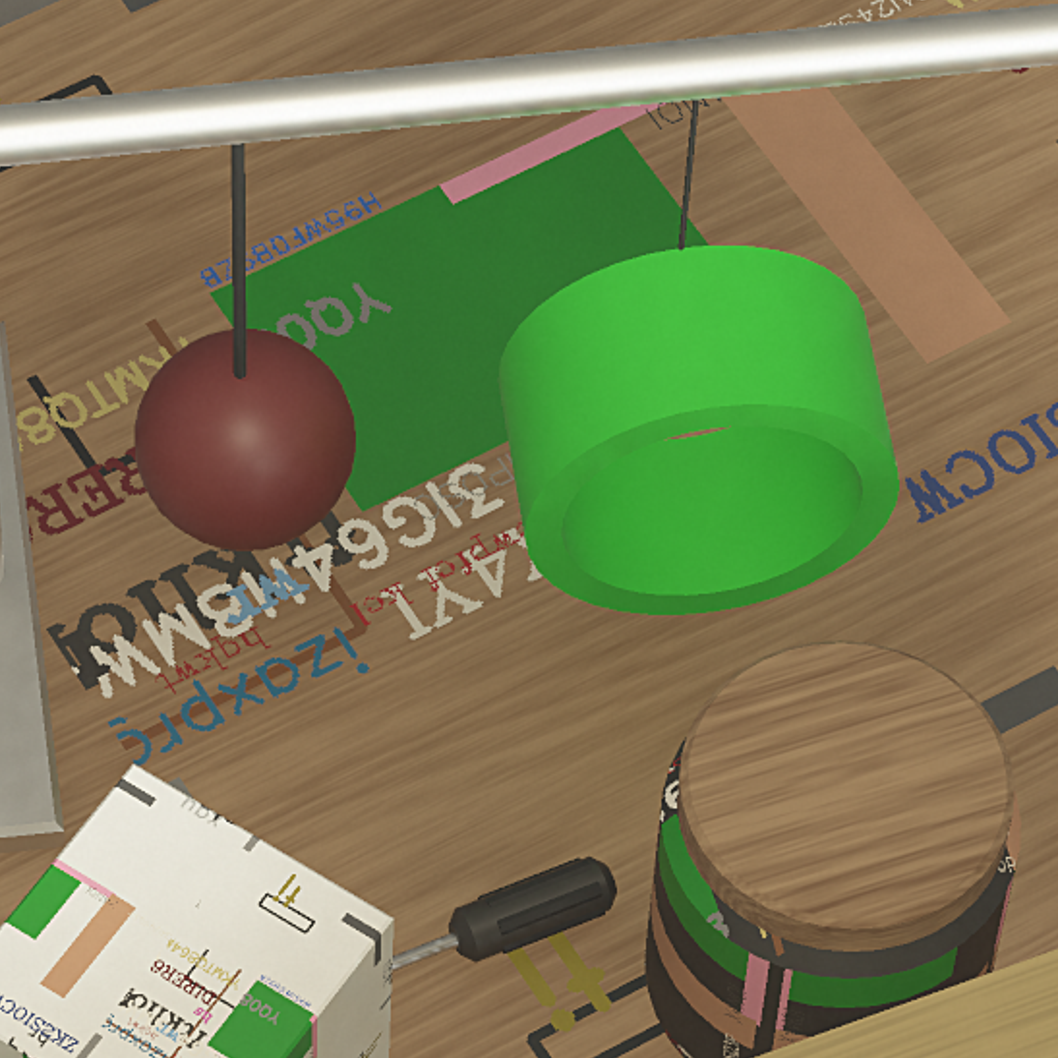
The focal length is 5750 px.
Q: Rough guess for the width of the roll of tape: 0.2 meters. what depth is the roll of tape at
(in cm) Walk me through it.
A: True span ~ 9.2 cm
Opposite edges: (513, 463), (880, 396)
Span in the image = sqrt((880 - 513)**2 + (463 - 396)**2) = 373 px
Distance from the camera = focal length * true span / span in the image = 5750 * 9.2 / 373 = 141.8 cm
